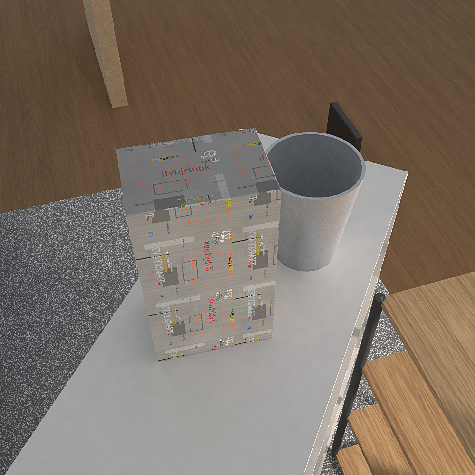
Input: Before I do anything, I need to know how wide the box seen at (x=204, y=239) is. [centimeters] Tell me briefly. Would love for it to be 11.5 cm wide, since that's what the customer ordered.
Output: The box seen at (x=204, y=239): about 9.6 cm.
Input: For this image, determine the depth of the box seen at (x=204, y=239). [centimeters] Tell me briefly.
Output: Close to 37.6 cm.
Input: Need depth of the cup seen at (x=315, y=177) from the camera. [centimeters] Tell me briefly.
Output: Around 53.3 cm.
